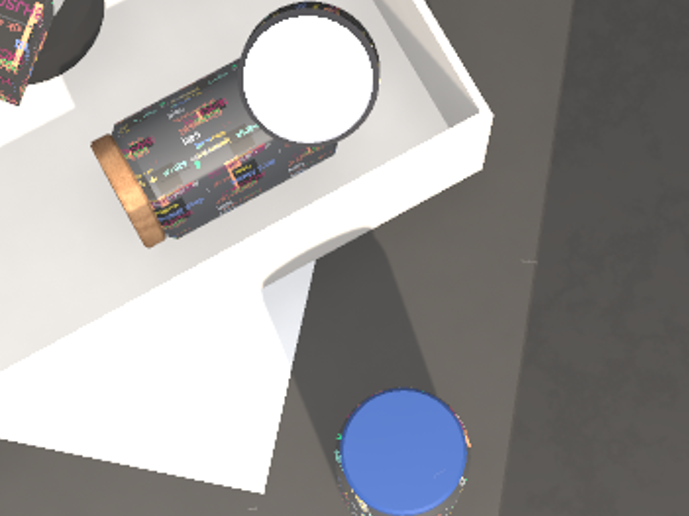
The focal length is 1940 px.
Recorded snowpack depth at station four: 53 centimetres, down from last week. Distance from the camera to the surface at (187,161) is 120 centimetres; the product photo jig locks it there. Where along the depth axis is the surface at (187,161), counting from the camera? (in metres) 1.2 meters.
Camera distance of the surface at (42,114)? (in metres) 1.293 meters.
